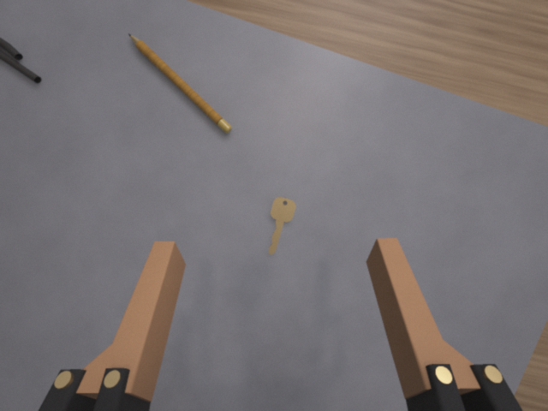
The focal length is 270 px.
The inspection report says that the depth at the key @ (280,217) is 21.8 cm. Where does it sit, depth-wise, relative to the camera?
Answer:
21.8 cm
